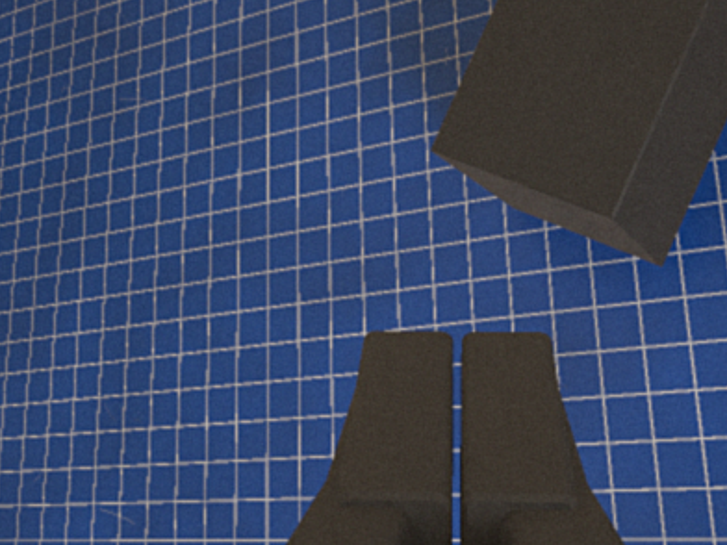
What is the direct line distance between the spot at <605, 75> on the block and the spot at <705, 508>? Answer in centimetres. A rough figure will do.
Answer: Approximately 14 centimeters
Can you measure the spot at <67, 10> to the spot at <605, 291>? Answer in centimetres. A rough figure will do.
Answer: Approximately 34 centimeters
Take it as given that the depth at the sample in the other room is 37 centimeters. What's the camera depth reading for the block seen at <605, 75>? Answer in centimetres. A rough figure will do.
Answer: Approximately 22 centimeters
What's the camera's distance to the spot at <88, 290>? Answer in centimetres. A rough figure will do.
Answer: Approximately 42 centimeters
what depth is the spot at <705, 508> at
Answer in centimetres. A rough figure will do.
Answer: Approximately 26 centimeters
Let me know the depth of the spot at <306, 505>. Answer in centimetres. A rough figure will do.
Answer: Approximately 34 centimeters
